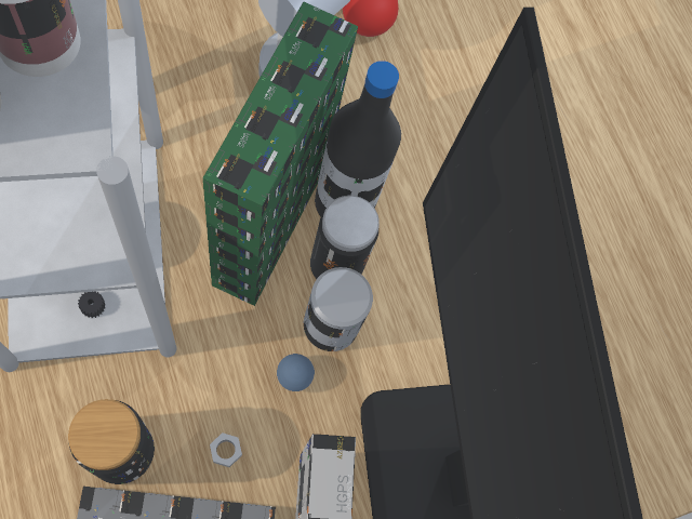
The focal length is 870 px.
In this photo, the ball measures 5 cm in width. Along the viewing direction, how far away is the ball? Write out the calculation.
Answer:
Actual span = 5.0 cm, as given
Endpoints: (277, 372), (314, 372)
Span in the image = 314 - 277 = 37 px
Depth = focal length · actual span / span in the image = 870 · 5.0 / 37 = 117.6 cm
